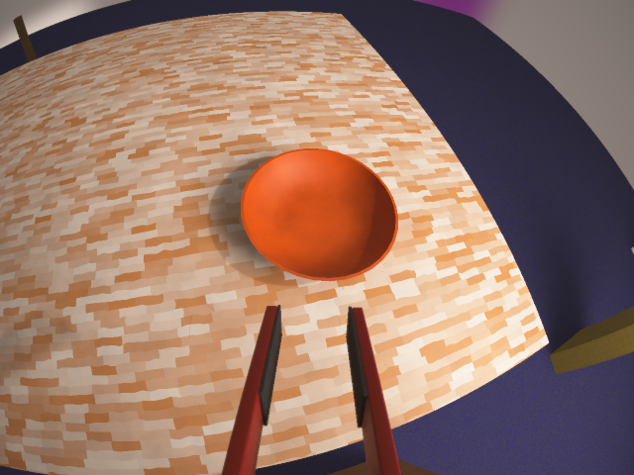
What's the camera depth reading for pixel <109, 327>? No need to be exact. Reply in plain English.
It's 23 cm away.
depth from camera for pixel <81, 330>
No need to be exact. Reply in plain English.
It's roughly 23 cm from the lens.
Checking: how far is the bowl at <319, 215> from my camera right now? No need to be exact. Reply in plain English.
Its depth is about 32 cm.
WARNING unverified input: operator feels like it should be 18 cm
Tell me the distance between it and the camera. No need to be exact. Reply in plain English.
It's about 32 cm away.
